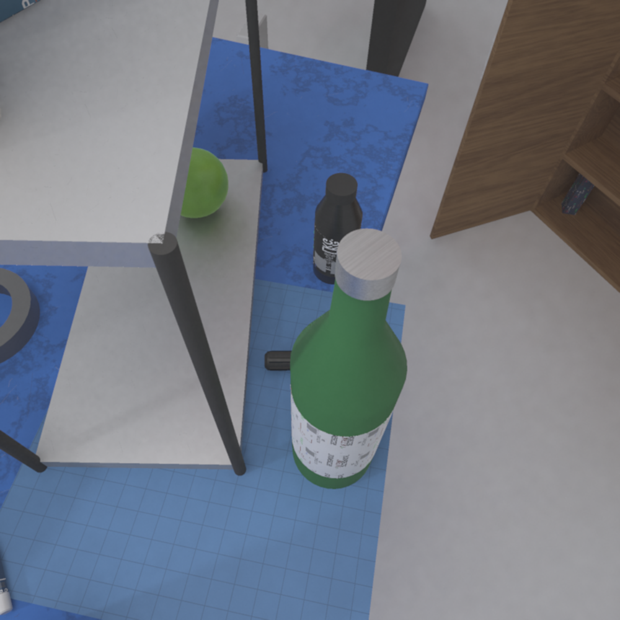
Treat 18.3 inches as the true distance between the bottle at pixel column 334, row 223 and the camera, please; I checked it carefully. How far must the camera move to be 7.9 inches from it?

10.4 inches.

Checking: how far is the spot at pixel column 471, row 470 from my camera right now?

45.3 inches.

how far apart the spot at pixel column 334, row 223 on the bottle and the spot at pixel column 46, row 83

10.7 inches.

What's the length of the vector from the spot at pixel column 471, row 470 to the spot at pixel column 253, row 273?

32.9 inches.

